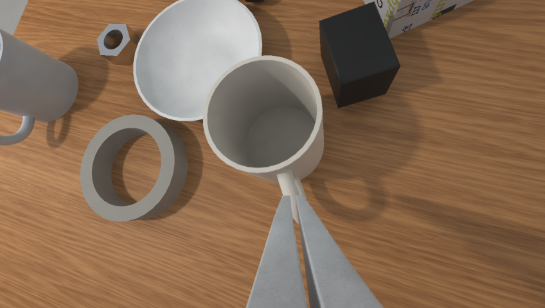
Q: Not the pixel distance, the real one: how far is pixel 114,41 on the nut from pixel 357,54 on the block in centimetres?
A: 27.5
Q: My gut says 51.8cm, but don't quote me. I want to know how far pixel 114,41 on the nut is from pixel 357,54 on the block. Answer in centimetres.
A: 27.5
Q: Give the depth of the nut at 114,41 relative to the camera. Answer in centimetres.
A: 30.2
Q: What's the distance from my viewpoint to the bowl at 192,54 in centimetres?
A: 28.2
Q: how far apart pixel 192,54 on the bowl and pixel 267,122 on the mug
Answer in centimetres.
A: 11.7
